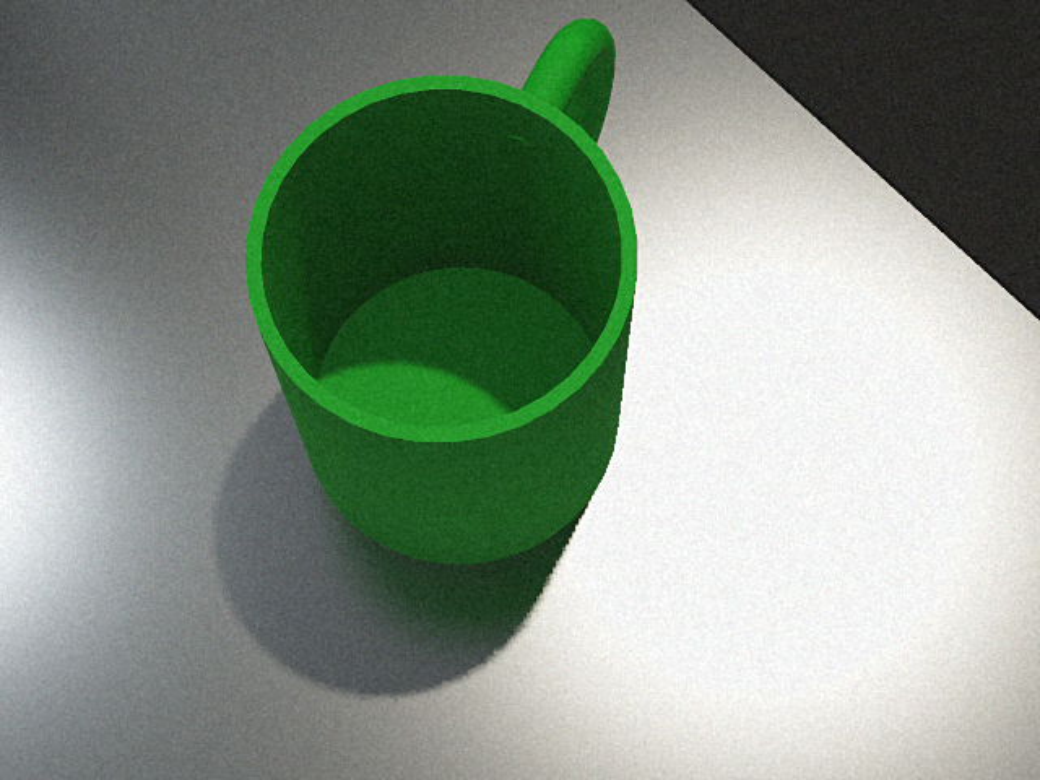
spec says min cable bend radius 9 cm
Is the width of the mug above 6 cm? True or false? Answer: True.
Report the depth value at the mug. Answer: 49.6 cm.
